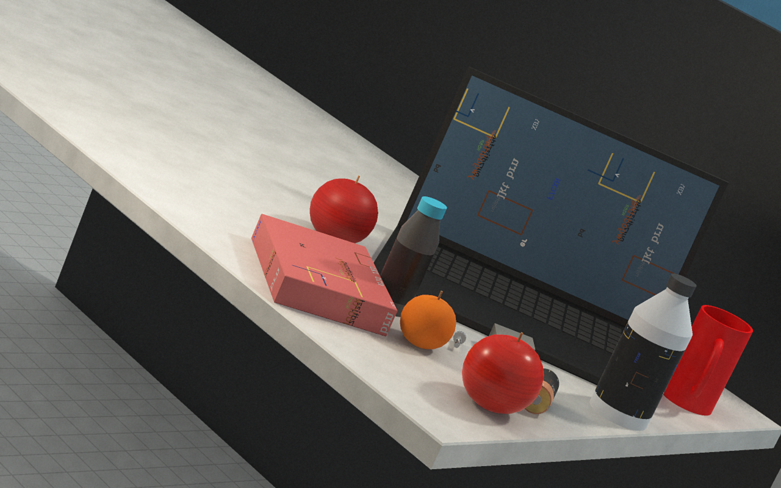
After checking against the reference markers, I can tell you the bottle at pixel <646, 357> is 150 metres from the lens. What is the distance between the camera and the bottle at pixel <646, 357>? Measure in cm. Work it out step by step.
150 metres can't be right, so I'll go by the picture.
Physical size ≈ 6.8 cm
Edge pixels: (621, 336), (677, 364)
Apparent size = √((677 − 621)² + (364 − 336)²) = 63 px
Focal length ≈ 1880 px
Depth = focal length × physical size / apparent size = 1880 × 6.8 / 63 = 202.9 cm
